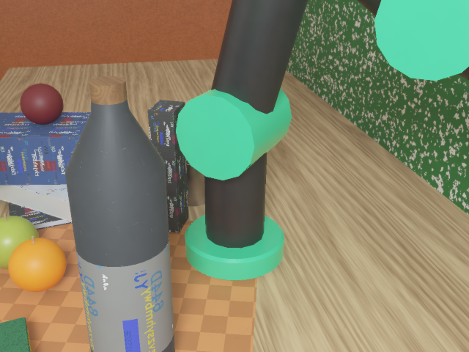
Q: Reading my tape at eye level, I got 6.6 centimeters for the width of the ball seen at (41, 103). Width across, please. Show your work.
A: Real size ≈ 6.6 cm (given)
No estimate is needed, so the answer is 6.6 cm.
